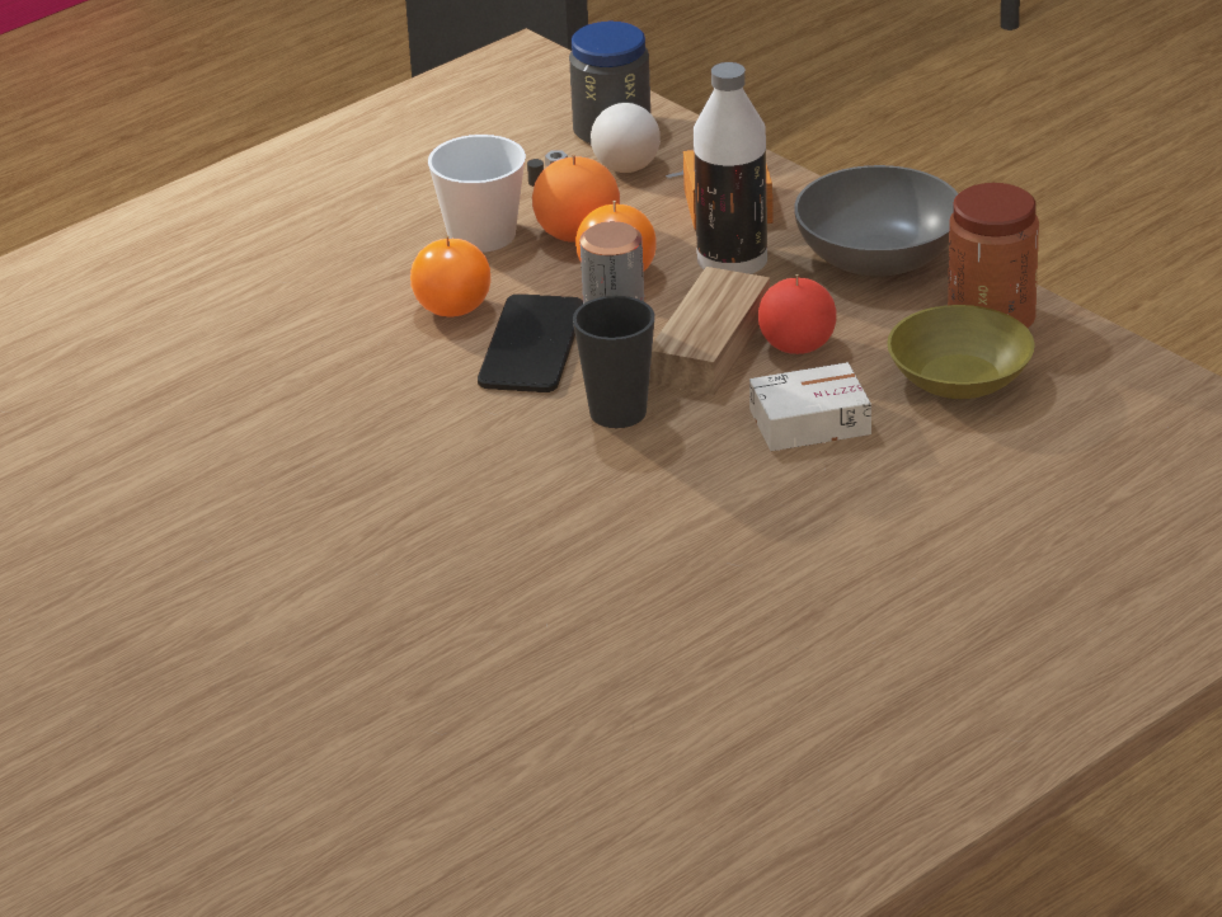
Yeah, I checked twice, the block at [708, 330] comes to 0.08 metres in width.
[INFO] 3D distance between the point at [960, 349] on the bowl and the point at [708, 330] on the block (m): 0.26
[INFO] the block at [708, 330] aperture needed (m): 0.08
